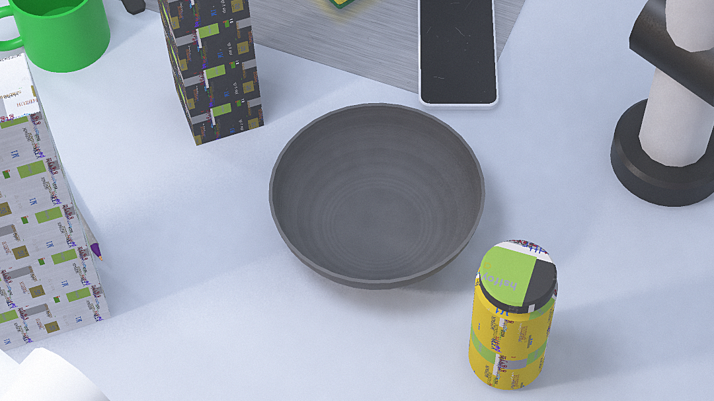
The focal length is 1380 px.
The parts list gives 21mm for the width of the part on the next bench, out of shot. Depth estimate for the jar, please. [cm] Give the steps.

Actual size ≈ 5.9 cm
Edge pixels: (472, 307), (550, 322)
Size in pixels = √((550 - 472)² + (322 - 307)²) = 79 px
Depth = focal length × actual size / size in pixels = 1380 × 5.9 / 79 = 103.1 cm
